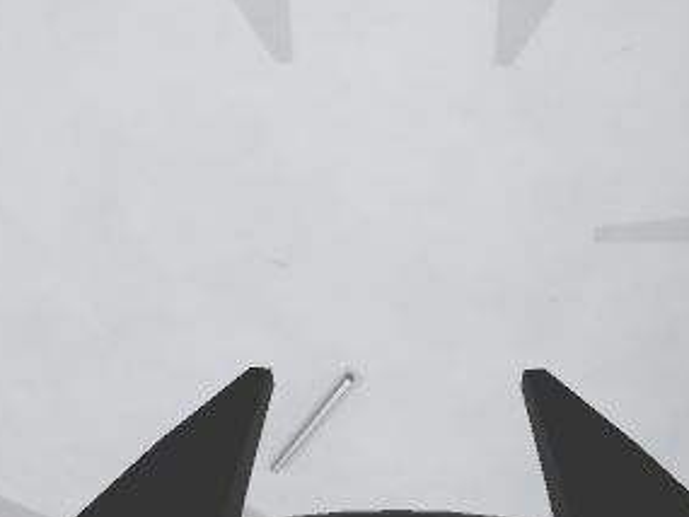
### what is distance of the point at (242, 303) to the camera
around 21.8 cm

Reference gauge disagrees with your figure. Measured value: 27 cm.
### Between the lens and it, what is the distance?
27 cm

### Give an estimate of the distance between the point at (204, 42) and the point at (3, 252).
around 18.6 cm

